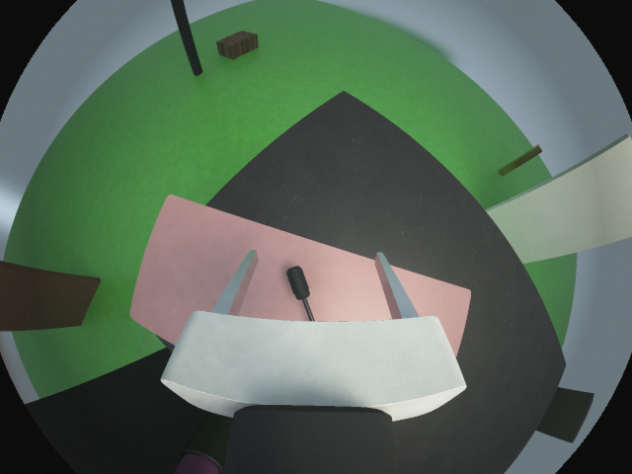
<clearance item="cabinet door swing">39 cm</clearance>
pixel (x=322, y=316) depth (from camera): 29.1 cm.
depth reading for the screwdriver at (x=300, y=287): 27.6 cm.
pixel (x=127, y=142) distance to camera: 127.4 cm.
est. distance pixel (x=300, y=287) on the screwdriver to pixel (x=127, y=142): 225.4 cm.
